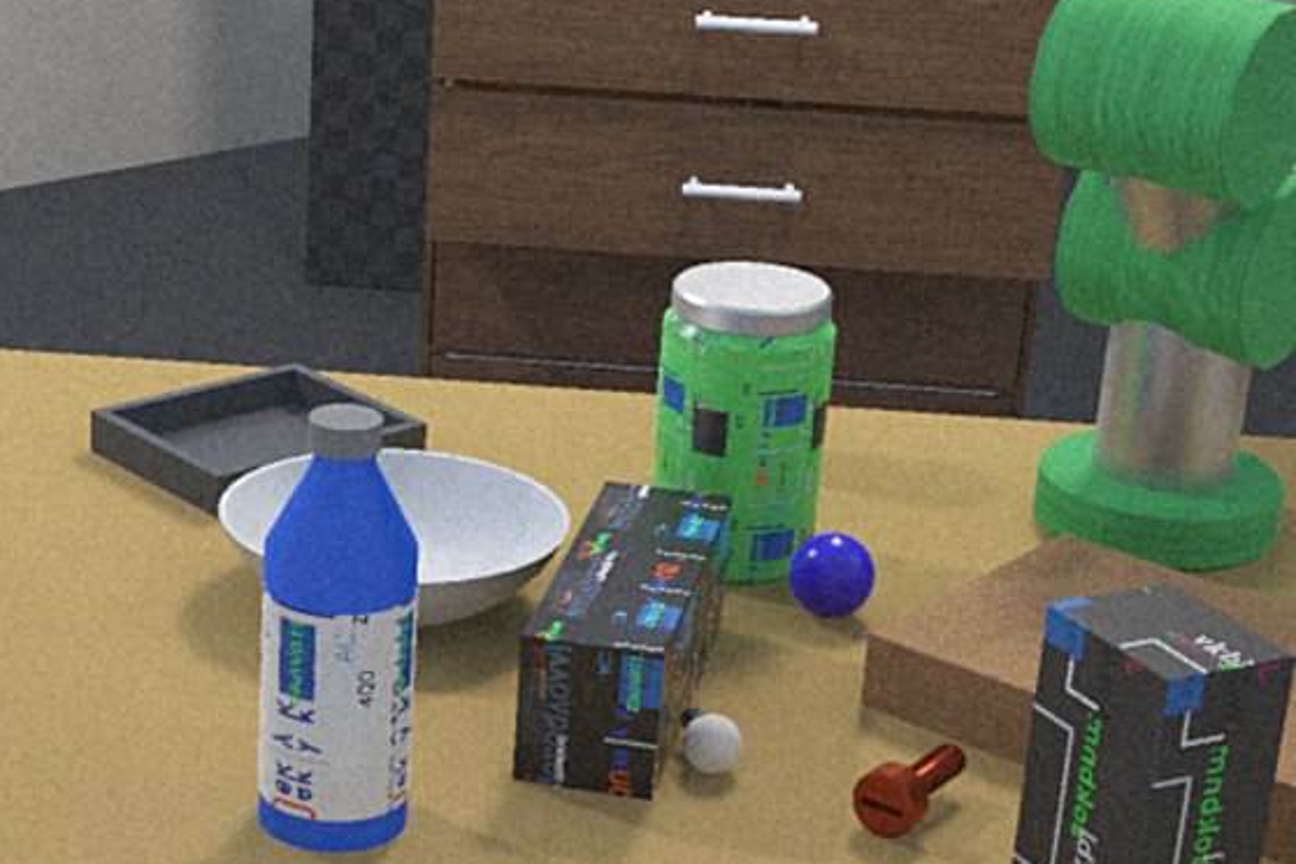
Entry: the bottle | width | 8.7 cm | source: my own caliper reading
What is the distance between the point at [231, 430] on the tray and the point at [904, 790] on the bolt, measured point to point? Straight line: 78 cm.
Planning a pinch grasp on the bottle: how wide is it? 8.7 cm
